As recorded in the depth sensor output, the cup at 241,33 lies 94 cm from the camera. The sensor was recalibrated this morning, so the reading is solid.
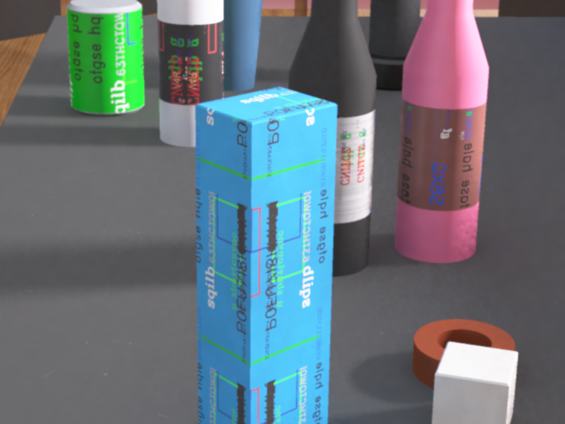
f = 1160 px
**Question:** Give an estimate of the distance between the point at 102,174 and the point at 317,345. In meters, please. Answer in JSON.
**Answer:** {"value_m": 0.354}

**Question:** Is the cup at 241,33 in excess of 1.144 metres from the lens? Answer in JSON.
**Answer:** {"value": false}

